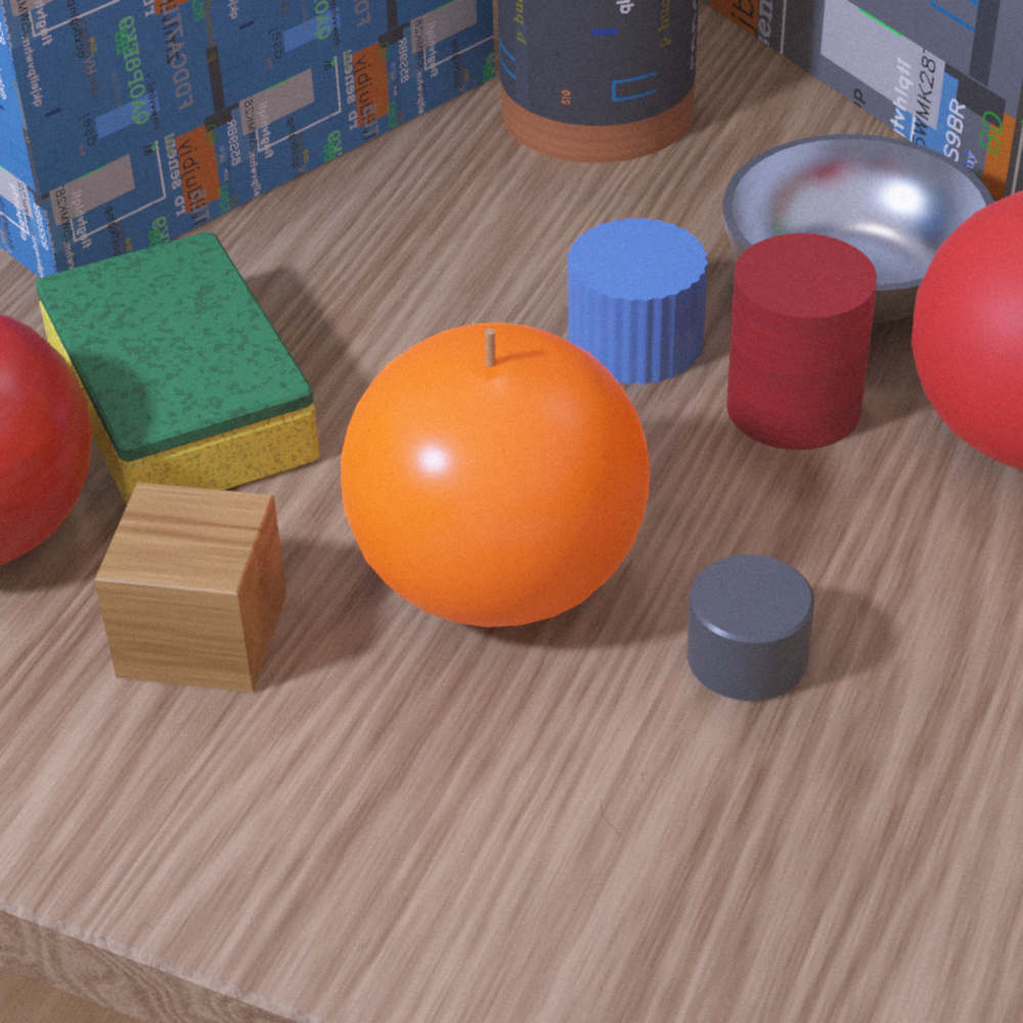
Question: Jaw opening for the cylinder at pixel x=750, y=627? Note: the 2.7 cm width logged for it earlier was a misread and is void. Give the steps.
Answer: Depth: about 53.6 cm
Edge pixels: (688, 623), (810, 631)
Size in the image = sqrt((810 - 688)^2 + (631 - 623)^2) = 122 px
Focal length: about 2120 px
Physical size = depth * size in the image / focal length = 53.6 * 122 / 2120 = 3.1 cm
